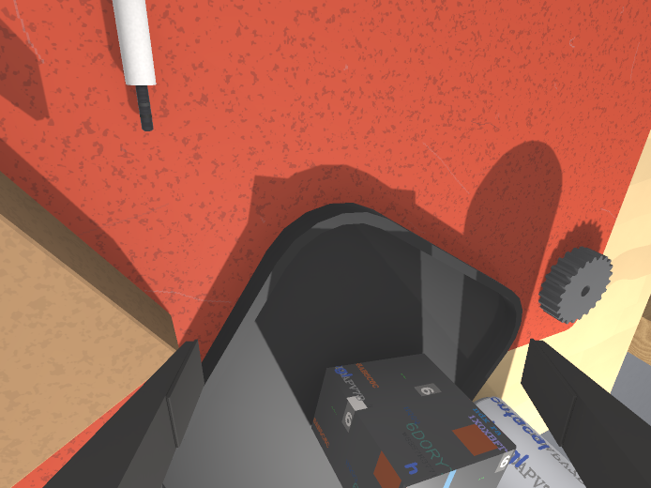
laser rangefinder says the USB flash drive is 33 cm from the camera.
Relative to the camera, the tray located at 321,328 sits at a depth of 20.5 cm.
